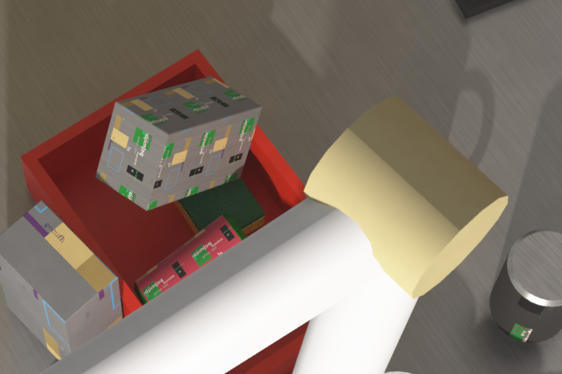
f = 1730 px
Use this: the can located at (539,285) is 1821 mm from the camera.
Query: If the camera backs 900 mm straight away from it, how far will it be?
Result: 2721 mm
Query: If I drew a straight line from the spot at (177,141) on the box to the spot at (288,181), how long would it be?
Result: 164 mm
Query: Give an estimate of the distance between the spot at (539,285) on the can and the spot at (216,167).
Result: 369 mm
